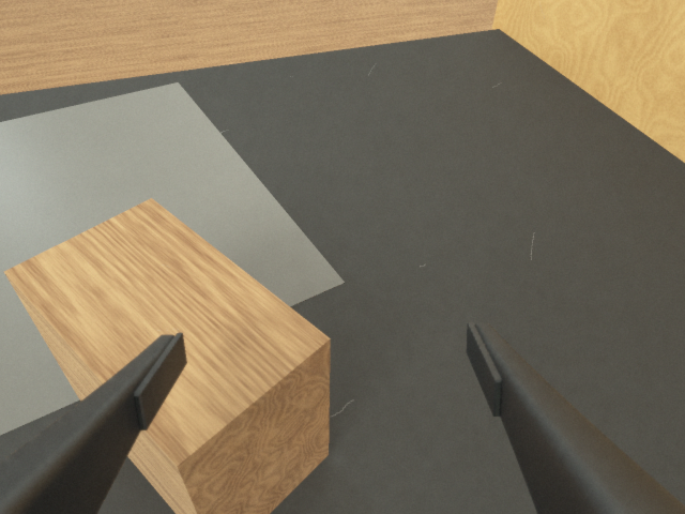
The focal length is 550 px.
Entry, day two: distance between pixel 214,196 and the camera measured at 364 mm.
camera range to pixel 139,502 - 225 mm
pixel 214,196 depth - 364 mm
